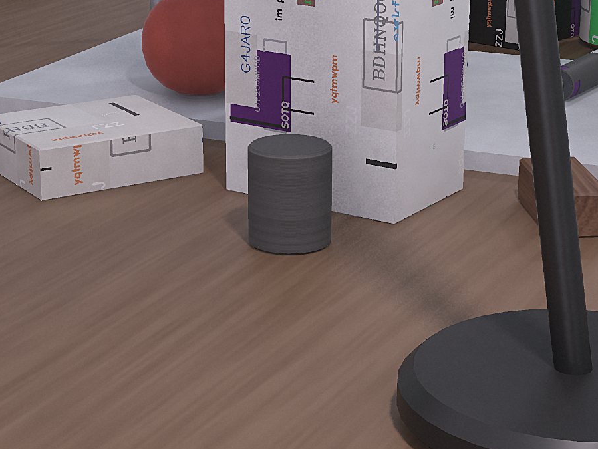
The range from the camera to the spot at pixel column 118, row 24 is 112.6 centimeters.
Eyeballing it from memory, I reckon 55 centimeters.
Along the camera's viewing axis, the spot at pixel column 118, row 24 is 112.6 centimeters out.
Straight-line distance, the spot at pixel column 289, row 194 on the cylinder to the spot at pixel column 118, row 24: 49.7 centimeters.
